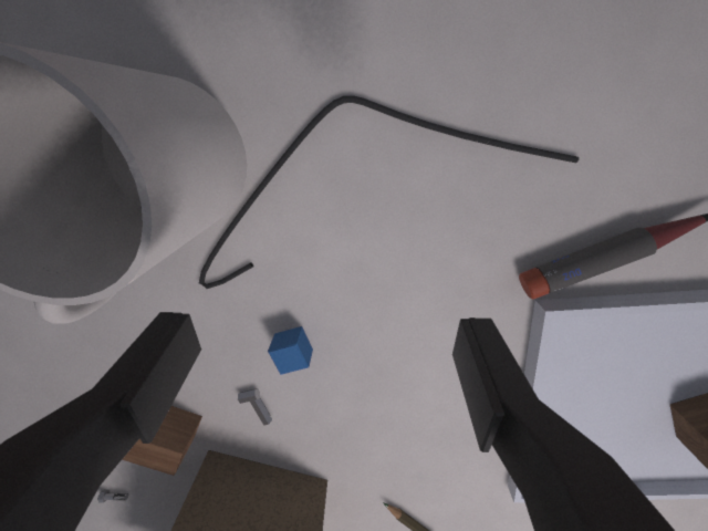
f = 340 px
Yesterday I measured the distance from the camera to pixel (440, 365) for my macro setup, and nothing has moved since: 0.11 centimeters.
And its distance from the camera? It looks closer to 25.4 centimeters, so I'd double-check that 0.11 centimeters.
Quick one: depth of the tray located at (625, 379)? around 25 centimeters
